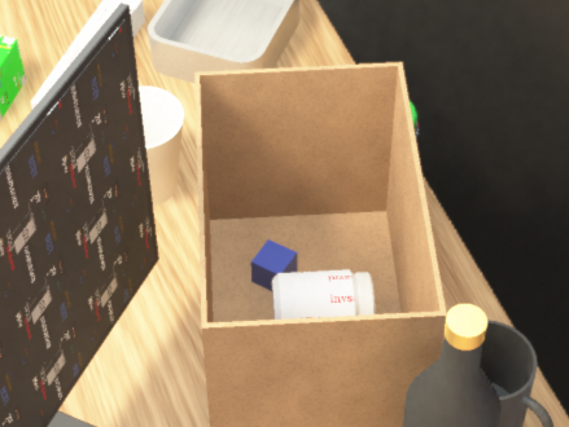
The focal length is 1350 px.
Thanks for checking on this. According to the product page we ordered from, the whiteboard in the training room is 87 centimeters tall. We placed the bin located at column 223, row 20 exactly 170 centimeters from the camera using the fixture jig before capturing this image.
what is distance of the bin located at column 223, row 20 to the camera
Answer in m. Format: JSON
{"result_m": 1.7}
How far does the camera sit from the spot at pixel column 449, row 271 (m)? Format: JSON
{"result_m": 1.45}
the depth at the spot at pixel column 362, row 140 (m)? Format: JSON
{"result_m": 1.41}
